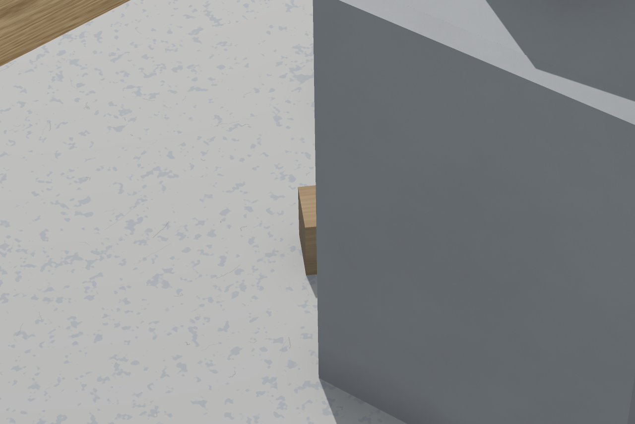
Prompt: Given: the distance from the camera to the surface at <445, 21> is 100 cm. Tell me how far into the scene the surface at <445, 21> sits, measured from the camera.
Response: 100 cm

